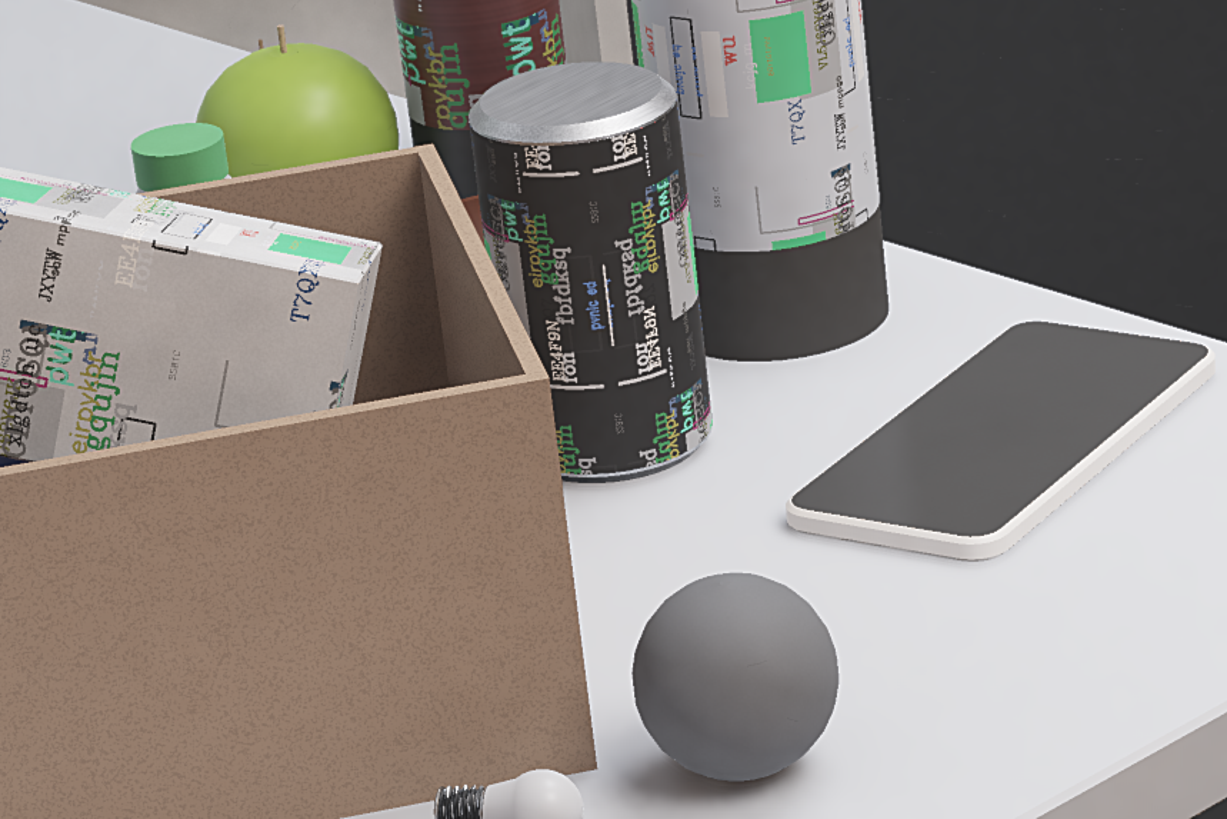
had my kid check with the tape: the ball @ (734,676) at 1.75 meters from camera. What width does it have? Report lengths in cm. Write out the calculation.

Distance from the camera: about 175.0 cm (given)
Endpoints: (632, 676), (839, 676)
Apparent size = 839 - 632 = 207 px
Focal length: about 4710 px
Actual size = distance from the camera * apparent size / focal length = 175.0 * 207 / 4710 = 7.7 cm
